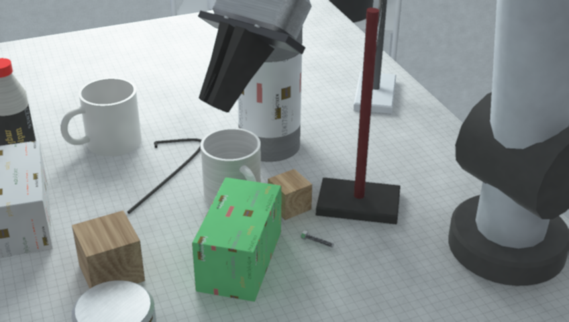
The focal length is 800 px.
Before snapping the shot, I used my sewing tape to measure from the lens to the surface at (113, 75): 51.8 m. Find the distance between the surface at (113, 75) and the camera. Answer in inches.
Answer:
About 51.8 inches, going by the photo. Is 51.8 m a typo?
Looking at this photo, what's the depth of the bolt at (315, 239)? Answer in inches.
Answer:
38.1 inches
